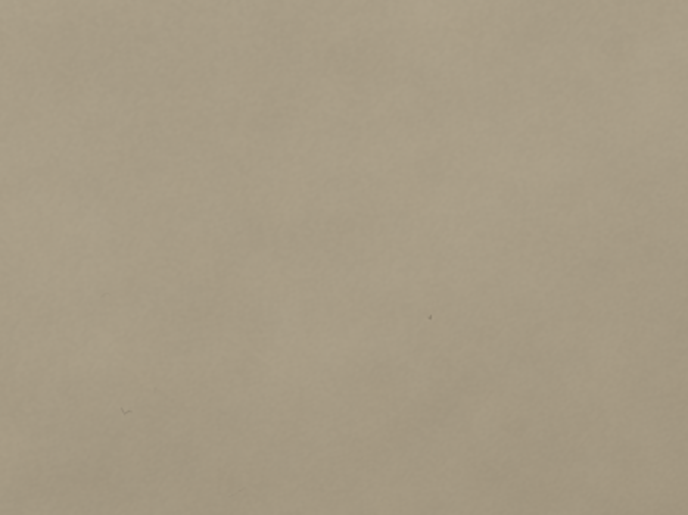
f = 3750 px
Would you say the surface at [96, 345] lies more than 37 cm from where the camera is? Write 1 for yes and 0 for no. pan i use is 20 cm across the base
1
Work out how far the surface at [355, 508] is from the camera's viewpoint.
49.9 cm
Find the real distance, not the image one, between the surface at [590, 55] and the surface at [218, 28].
5.1 cm
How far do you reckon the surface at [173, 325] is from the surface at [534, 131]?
5.1 cm
